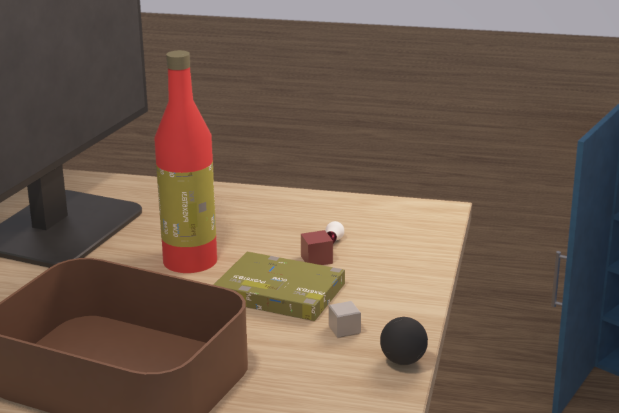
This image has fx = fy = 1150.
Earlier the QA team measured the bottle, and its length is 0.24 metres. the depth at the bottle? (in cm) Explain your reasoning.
Actual size = 24.0 cm (given)
Edge pixels: (178, 50), (189, 272)
Size in the image = √((189 − 178)² + (272 − 50)²) = 222 px
Depth = focal length × actual size ÷ size in the image = 1150 × 24.0 ÷ 222 = 124.3 cm
